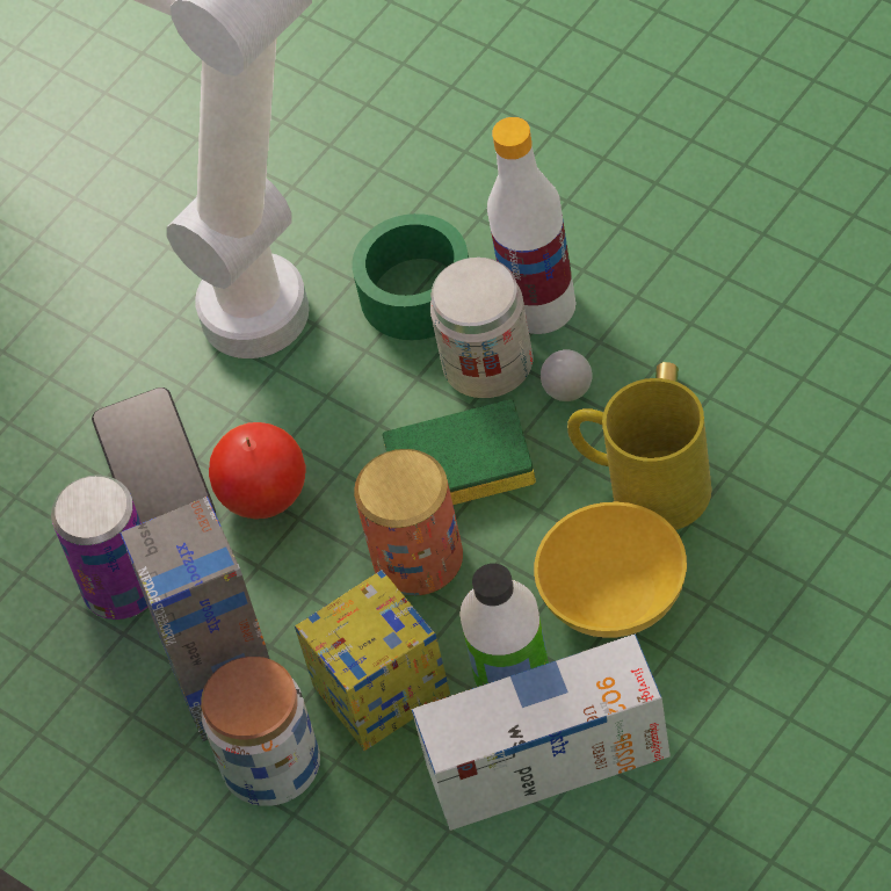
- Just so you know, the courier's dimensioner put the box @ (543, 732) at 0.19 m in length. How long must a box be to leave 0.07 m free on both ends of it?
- 0.33 m
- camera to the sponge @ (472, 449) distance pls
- 2.79 m
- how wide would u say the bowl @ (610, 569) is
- 0.12 m
